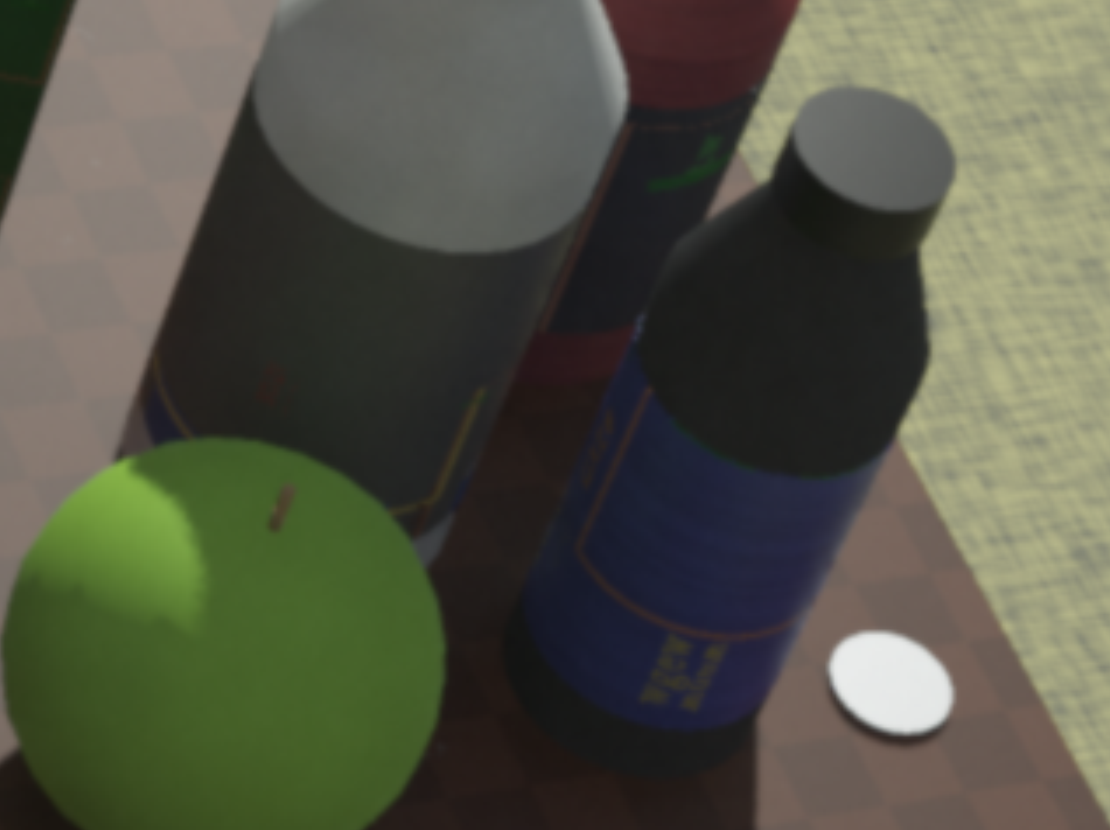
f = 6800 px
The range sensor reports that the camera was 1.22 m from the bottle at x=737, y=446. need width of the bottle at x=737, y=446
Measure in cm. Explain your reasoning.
Depth = 122.0 cm (from the question)
Opposite edges: (619, 371), (870, 487)
Span in pixels = sqrt((870 - 619)**2 + (487 - 371)**2) = 277 px
True span = depth * span in pixels / focal length = 122.0 * 277 / 6800 = 5.0 cm
